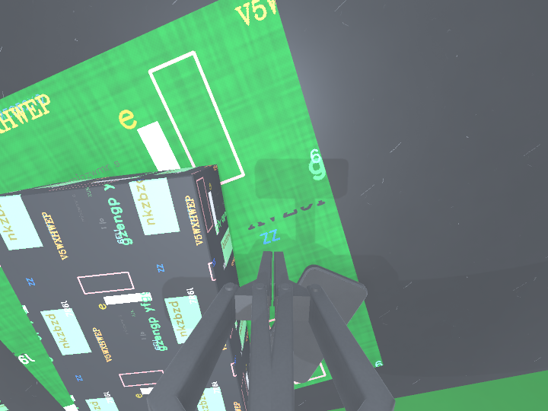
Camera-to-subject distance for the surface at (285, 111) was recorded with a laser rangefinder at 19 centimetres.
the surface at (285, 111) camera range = 19 centimetres
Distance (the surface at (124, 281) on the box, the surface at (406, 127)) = 26.3 centimetres
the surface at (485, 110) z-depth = 19.2 centimetres
